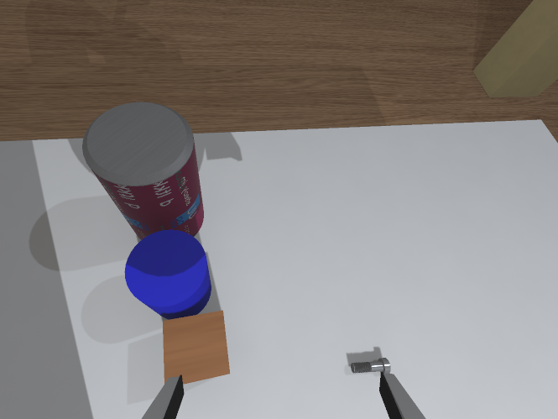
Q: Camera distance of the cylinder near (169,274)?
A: about 20 cm
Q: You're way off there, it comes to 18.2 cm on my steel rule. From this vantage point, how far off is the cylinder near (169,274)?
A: 18.2 cm
